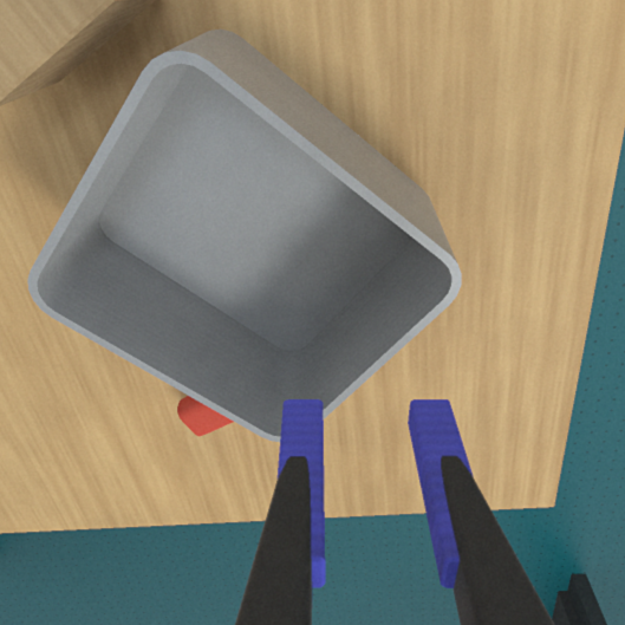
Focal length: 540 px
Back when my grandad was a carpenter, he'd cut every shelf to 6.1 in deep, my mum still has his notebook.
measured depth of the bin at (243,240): 10.8 in
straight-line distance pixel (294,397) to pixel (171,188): 4.7 in
